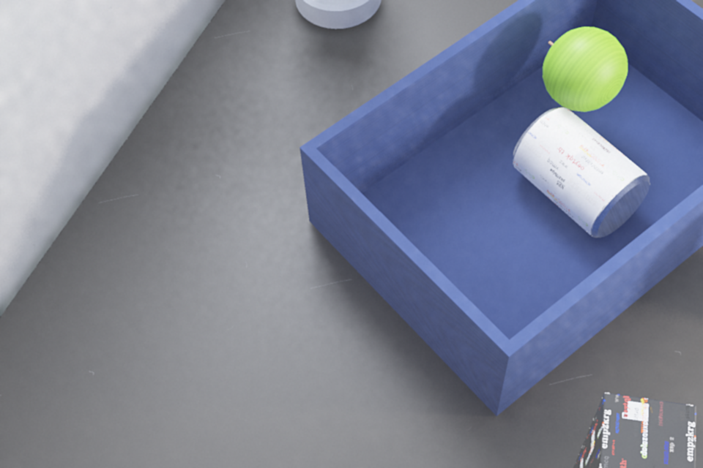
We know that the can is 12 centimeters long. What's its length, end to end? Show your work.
Real span = 12.0 cm (your figure)
So the length is 12.0 cm.
